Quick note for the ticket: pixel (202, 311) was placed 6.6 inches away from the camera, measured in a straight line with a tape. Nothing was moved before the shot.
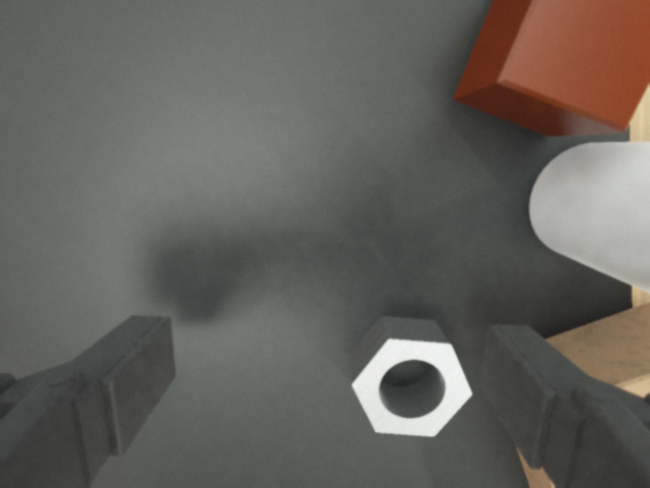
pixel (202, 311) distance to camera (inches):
6.6
